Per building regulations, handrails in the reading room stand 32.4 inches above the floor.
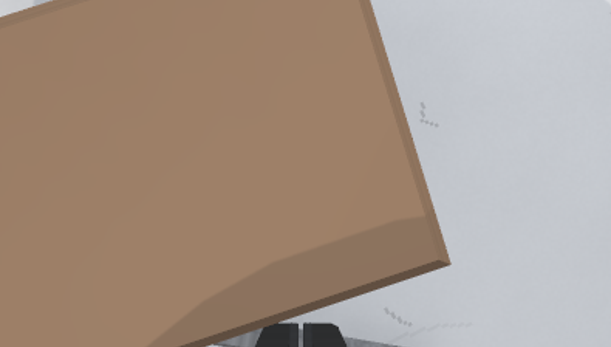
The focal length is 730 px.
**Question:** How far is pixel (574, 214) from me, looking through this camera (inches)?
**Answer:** 5.3 inches

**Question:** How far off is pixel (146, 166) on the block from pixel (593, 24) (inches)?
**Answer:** 3.6 inches

